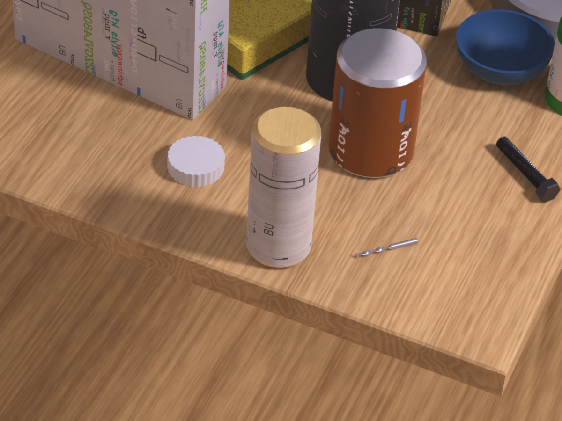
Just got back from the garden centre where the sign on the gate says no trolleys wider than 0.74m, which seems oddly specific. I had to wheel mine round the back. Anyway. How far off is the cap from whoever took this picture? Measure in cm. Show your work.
True size ≈ 4.8 cm
Edge pixels: (167, 161), (224, 161)
Size in pixels = 224 - 167 = 57 px
Focal length ≈ 1850 px
Distance = focal length * true size / size in pixels = 1850 * 4.8 / 57 = 155.8 cm
